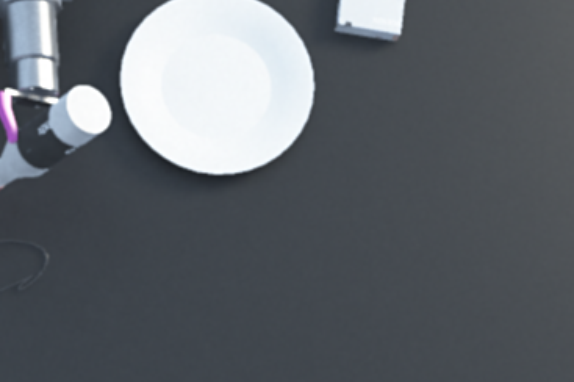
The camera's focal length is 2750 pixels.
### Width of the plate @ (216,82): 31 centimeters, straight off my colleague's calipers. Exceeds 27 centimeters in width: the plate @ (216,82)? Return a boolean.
True

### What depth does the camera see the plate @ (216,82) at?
448 centimeters

